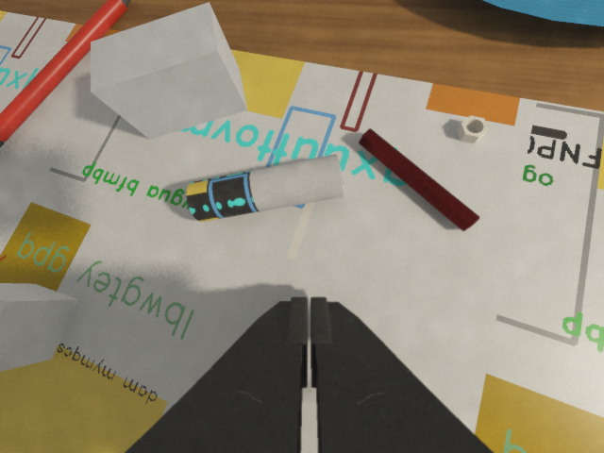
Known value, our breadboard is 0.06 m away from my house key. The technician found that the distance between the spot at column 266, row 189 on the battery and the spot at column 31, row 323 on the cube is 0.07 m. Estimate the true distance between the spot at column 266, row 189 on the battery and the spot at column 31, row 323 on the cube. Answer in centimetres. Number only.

7

